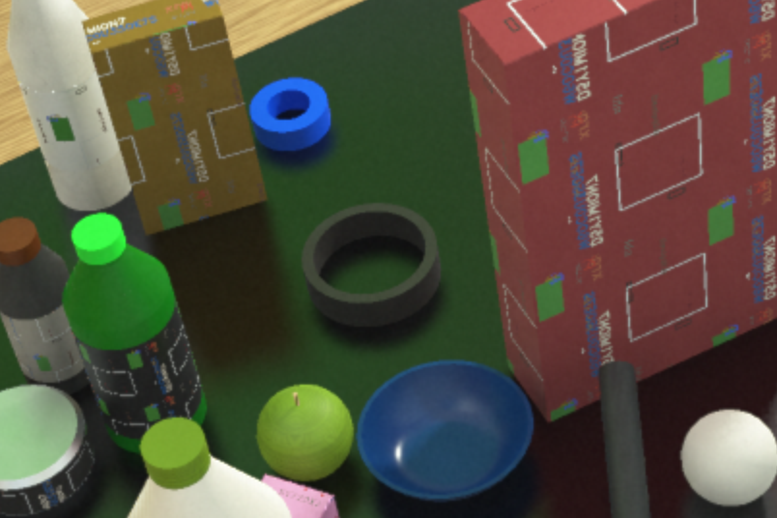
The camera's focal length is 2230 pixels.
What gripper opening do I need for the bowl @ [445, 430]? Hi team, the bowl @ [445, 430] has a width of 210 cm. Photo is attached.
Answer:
Roughly 11 cm. The 210 cm figure must have the wrong number or unit.
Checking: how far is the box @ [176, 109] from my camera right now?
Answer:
About 149 cm
